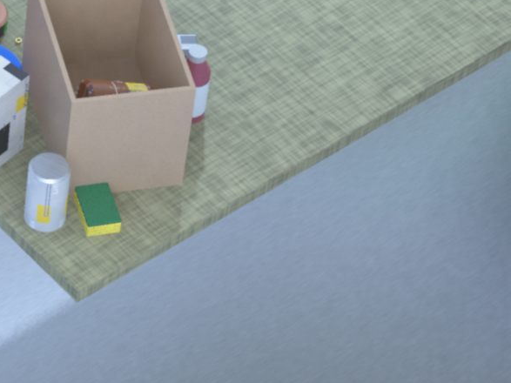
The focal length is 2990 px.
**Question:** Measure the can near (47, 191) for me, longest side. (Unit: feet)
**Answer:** 0.4 feet

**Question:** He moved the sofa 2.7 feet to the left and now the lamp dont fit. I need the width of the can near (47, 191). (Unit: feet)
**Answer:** 0.2 feet

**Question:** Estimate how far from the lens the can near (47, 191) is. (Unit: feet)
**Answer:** 15.3 feet

